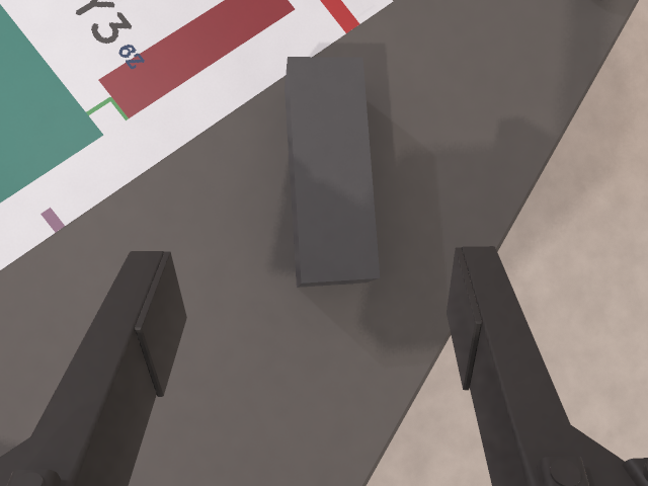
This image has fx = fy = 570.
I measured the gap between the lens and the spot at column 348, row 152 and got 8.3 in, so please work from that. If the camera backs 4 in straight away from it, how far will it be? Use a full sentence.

That would be 12.3 in.

